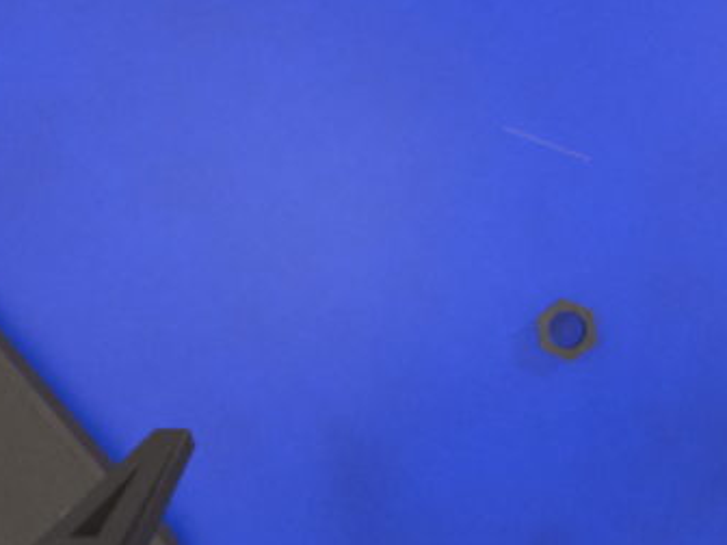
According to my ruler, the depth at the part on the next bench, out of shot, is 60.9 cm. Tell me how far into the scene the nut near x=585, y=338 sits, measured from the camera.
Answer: It's roughly 13.5 cm from the lens.
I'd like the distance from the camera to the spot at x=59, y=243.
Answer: Approximately 17.7 cm.
